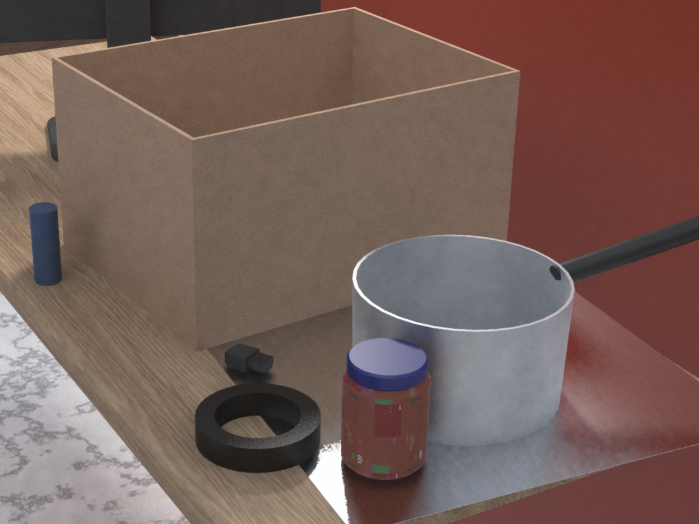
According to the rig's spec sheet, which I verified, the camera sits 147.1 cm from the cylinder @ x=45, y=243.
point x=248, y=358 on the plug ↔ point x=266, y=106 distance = 44 cm
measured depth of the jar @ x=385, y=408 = 114.5 cm
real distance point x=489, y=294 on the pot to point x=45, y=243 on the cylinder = 46.2 cm
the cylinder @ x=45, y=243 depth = 147.1 cm
